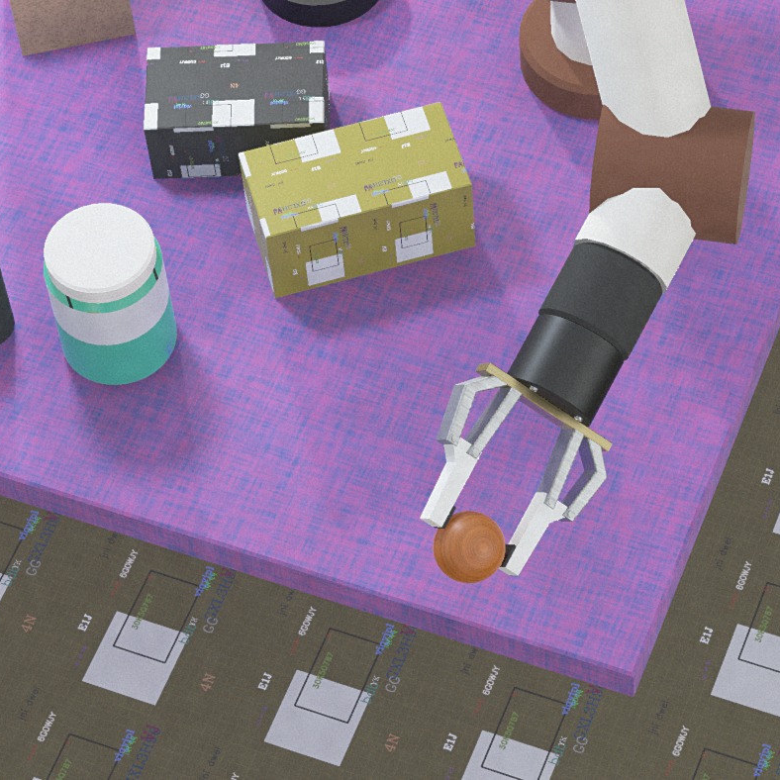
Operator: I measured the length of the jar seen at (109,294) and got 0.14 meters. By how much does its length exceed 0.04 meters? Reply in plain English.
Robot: That comes to 0.1 meters.
